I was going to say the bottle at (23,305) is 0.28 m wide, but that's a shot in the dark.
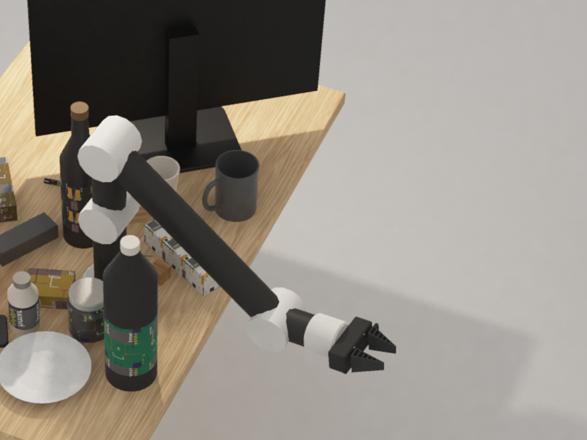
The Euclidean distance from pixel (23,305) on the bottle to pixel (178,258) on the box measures 0.3 m.
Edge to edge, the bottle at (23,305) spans 0.05 m.
